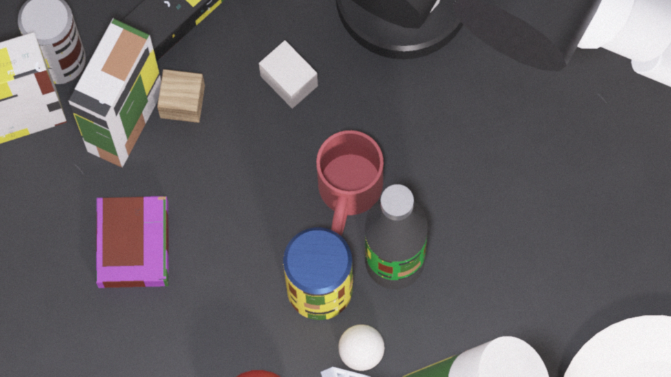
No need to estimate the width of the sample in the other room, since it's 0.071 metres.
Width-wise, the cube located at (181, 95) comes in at 0.04 metres.
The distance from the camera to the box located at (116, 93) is 2.46 metres.
